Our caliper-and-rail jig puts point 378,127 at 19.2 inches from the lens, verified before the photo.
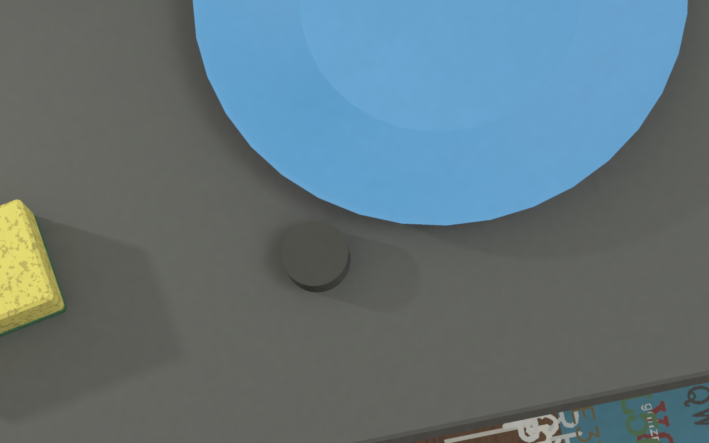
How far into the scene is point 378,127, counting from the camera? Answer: 19.2 inches
